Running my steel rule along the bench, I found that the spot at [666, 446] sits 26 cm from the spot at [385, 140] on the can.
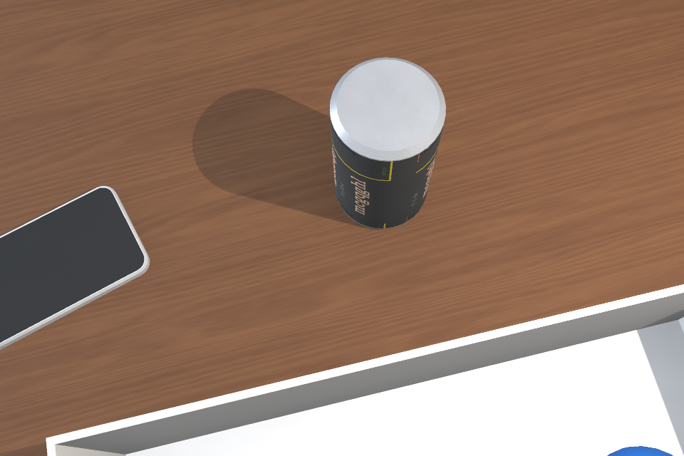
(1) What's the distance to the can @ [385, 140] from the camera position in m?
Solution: 0.399 m
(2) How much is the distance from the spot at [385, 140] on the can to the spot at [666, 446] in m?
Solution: 0.26 m
